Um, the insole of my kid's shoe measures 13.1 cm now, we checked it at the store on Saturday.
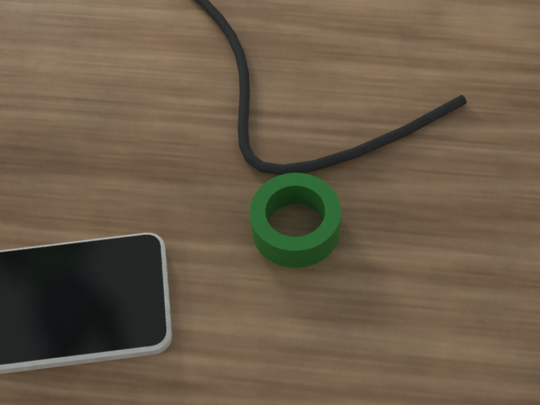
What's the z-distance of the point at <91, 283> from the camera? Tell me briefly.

Looks like 52.9 cm.

